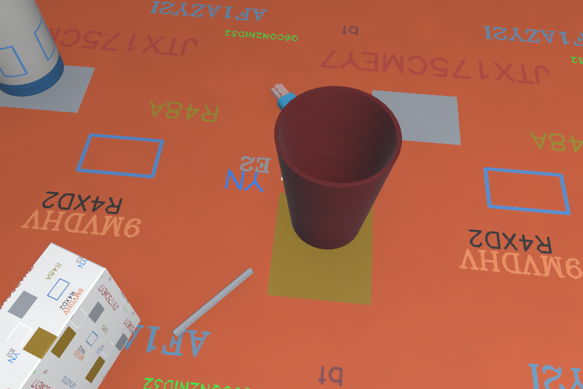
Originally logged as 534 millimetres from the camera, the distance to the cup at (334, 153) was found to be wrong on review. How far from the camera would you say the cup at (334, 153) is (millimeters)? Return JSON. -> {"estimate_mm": 407}
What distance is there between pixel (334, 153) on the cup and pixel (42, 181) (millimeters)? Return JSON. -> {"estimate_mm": 240}
